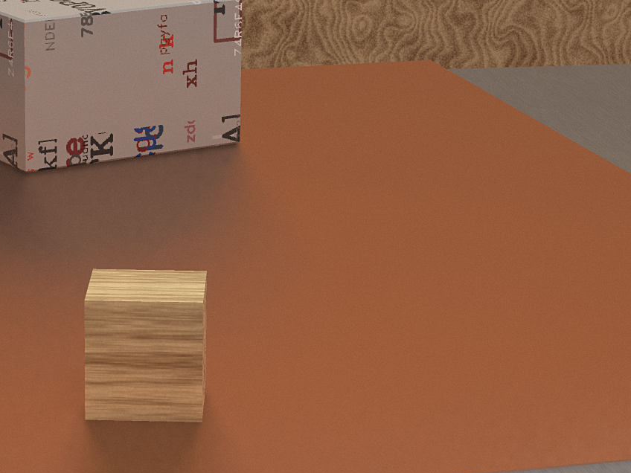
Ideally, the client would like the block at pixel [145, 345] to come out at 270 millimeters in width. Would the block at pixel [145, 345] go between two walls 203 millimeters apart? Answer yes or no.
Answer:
yes
